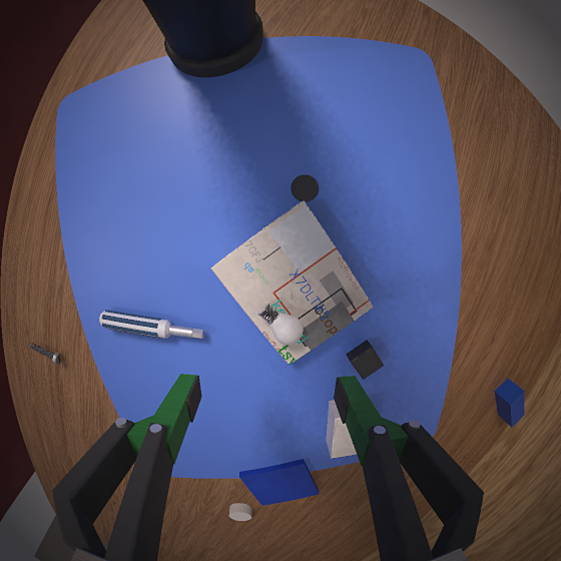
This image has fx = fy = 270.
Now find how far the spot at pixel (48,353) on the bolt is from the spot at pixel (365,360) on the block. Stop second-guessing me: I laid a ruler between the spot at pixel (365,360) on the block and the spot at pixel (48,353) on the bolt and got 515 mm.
The direct distance between the spot at pixel (365,360) on the block and the spot at pixel (48,353) on the bolt works out to 515 mm.
